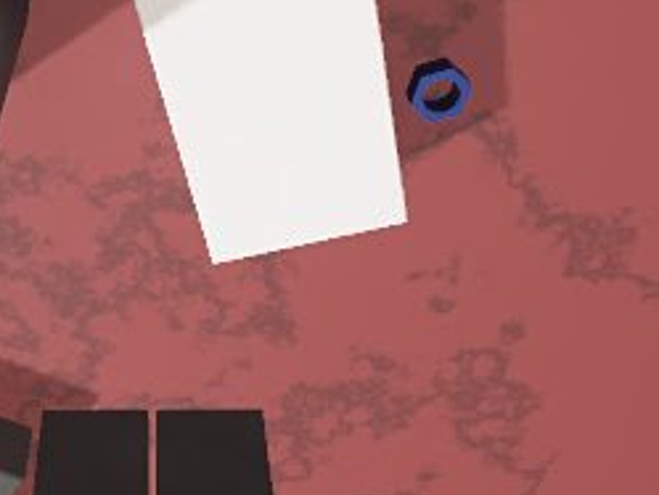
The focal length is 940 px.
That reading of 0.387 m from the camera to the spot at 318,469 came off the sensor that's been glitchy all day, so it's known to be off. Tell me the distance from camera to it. 0.32 m
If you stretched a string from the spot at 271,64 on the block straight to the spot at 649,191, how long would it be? 0.119 m
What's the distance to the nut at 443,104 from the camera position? 0.241 m
